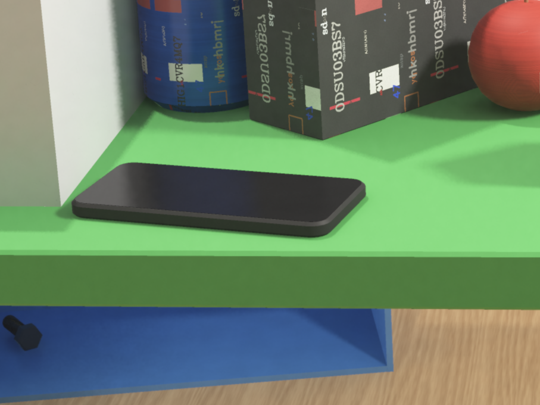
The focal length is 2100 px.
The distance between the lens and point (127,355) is 2.73 m.
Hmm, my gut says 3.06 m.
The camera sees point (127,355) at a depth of 2.73 m.
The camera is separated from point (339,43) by 1.16 m.
